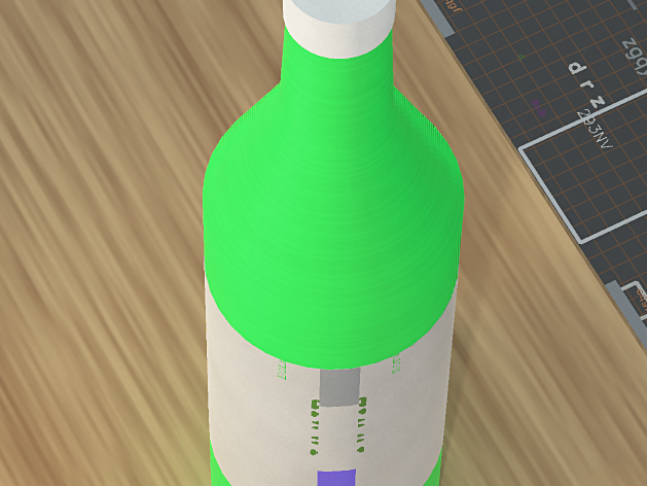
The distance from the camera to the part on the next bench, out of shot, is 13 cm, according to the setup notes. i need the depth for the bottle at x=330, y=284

106.7 cm

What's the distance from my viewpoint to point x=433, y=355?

113.1 cm

